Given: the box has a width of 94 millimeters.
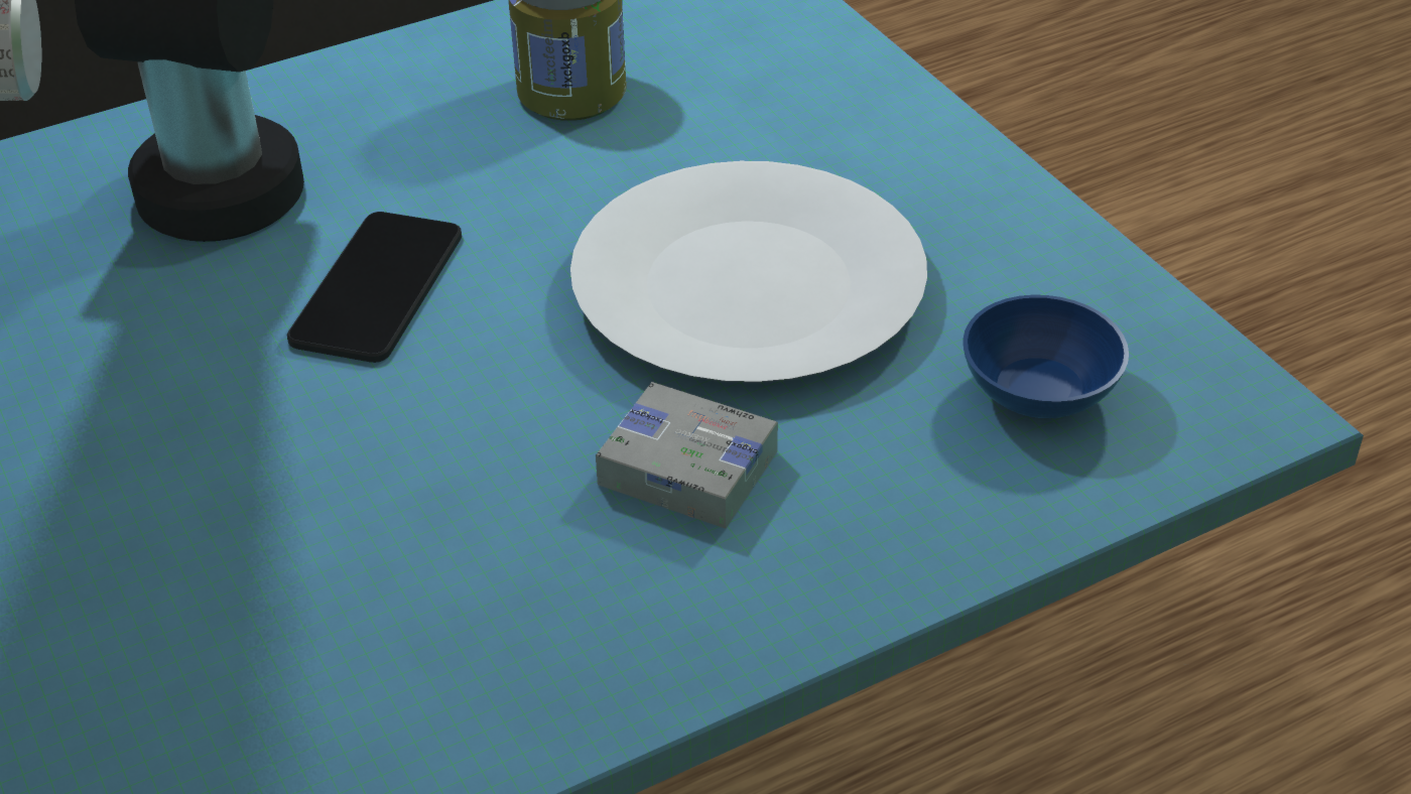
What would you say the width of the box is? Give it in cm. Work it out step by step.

Physical size = 9.4 cm (as stated)
No estimate is needed, so the answer is 9.4 cm.
